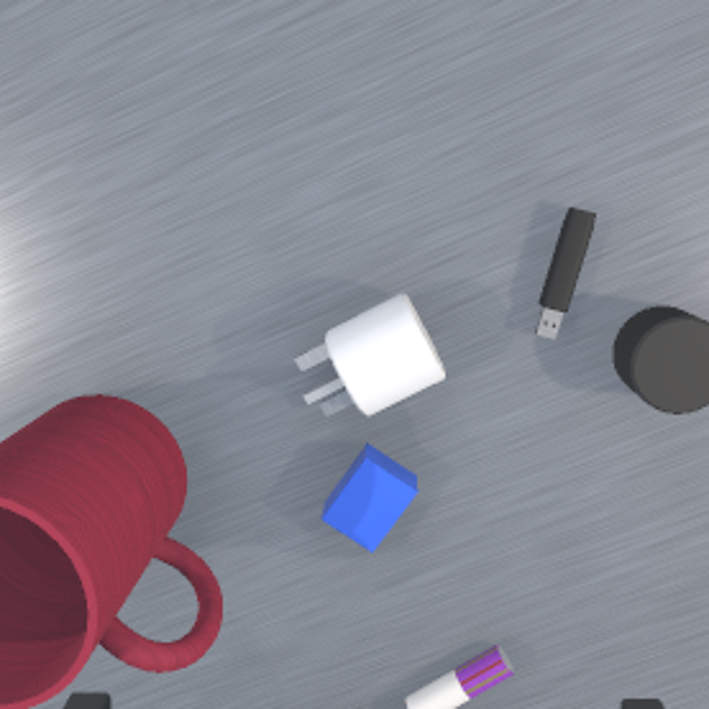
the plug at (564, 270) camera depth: 31.8 cm
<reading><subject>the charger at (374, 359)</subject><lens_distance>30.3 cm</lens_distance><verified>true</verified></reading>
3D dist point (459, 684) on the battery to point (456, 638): 2 cm
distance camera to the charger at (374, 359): 30.3 cm
